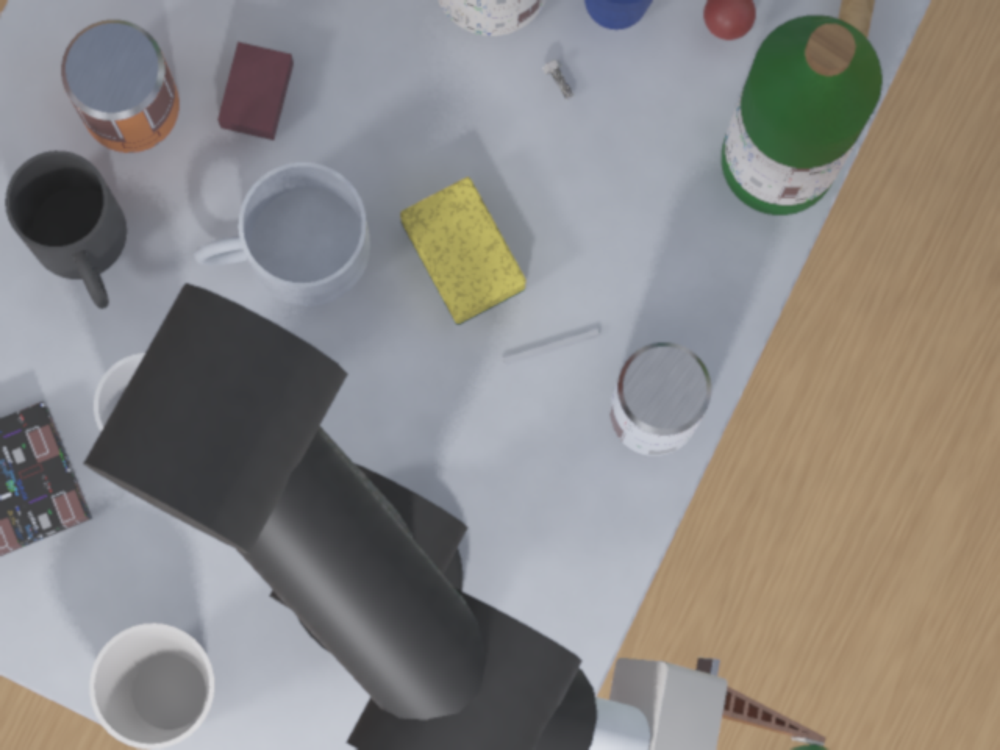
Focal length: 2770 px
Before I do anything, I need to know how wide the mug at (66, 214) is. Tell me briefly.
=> Probably around 0.07 m.
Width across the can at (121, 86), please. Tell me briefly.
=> My estimate is 0.07 m.
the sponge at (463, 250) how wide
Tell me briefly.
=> 0.06 m wide.
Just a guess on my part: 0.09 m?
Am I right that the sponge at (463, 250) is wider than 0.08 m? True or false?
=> False.
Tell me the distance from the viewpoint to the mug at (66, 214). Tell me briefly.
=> It's 2.06 m away.
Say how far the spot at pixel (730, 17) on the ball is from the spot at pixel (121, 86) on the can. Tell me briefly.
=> Estimated: 0.45 m.
